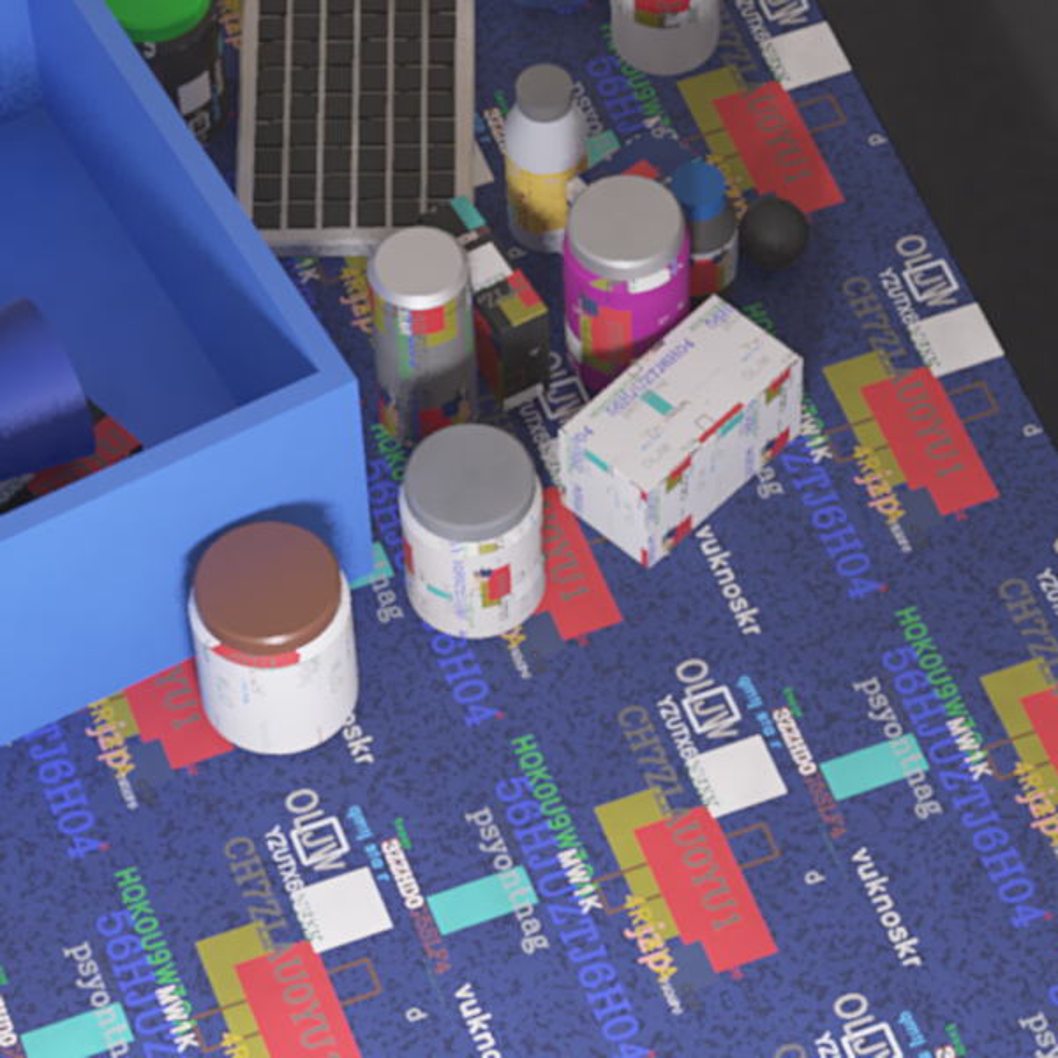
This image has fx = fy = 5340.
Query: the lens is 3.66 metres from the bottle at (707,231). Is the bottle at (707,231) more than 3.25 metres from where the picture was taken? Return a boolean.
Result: True
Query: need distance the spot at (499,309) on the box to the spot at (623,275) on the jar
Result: Straight line: 0.1 metres.
